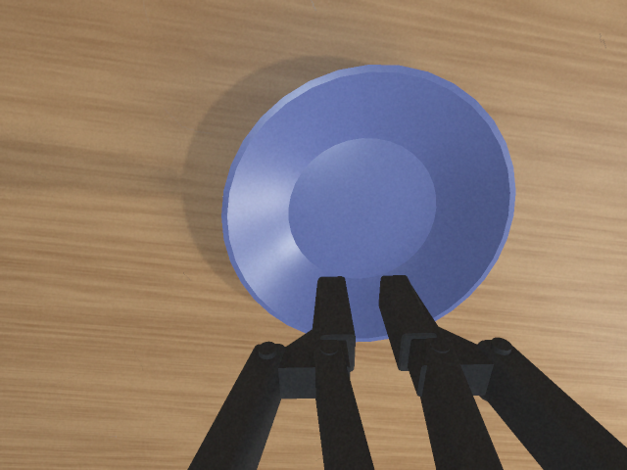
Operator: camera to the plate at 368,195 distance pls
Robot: 19.5 centimeters.
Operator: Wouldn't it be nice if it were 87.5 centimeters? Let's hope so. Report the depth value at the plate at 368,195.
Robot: 19.5 centimeters.
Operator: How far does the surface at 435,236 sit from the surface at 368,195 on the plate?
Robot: 5 centimeters.
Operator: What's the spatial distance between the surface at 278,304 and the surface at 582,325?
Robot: 22.7 centimeters.
